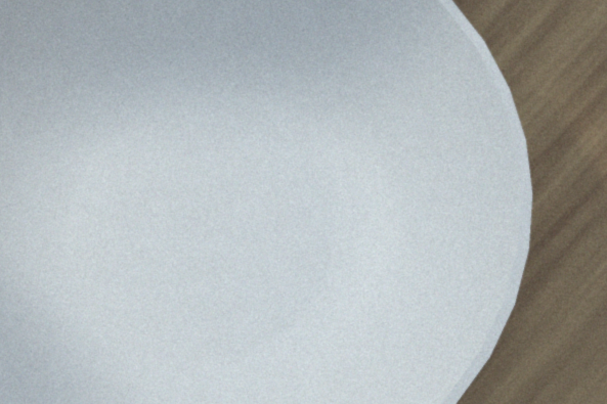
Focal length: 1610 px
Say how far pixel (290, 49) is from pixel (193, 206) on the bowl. 2 inches.
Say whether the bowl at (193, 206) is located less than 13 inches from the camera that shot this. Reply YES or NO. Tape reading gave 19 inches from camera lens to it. NO.
